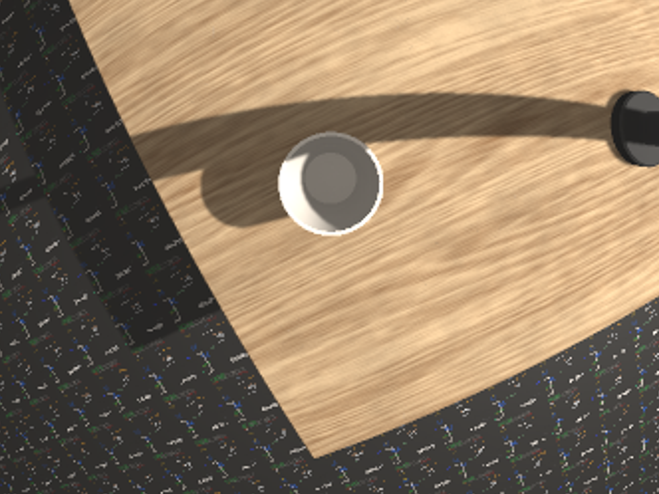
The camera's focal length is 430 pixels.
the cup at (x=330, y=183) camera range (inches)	16.5
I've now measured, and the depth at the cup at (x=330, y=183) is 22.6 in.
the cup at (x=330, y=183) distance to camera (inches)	22.6
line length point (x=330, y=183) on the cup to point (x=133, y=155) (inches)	43.6
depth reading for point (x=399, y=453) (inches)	65.4
